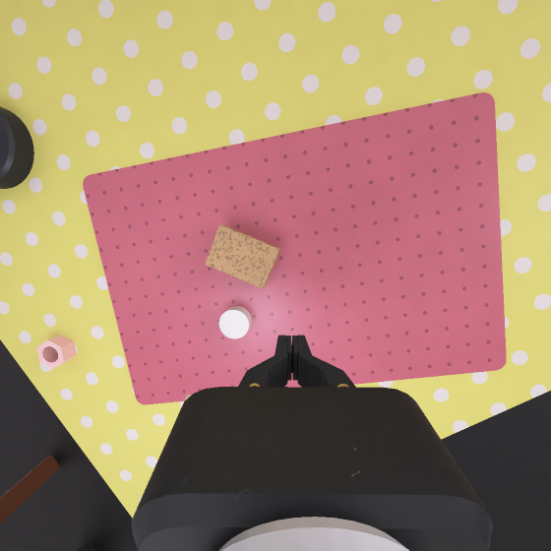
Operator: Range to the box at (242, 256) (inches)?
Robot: 9.2
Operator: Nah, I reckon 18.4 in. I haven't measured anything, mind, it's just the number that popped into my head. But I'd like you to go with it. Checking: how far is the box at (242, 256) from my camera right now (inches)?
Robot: 9.2
